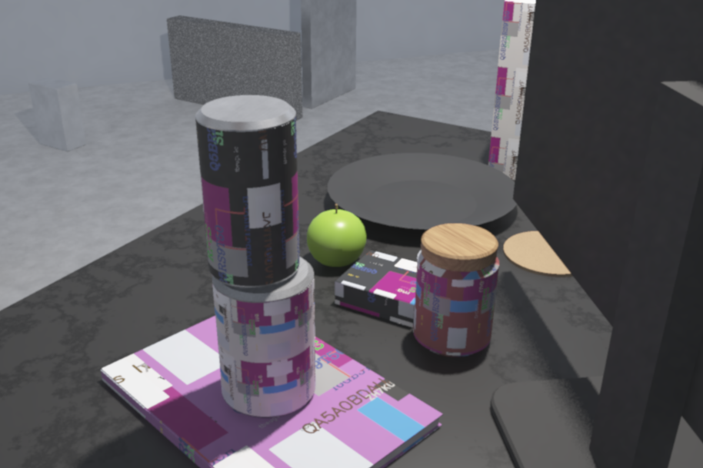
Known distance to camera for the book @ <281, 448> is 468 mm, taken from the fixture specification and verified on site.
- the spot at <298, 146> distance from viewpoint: 2661 mm
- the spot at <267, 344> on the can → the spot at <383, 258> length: 216 mm
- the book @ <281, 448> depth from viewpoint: 468 mm
